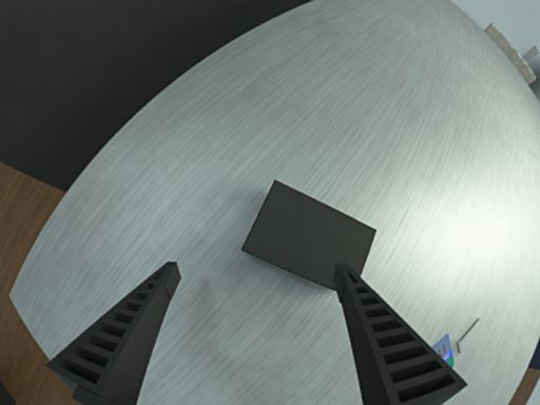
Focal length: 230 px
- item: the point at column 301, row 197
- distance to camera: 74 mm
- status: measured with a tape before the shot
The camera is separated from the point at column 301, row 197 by 74 mm.
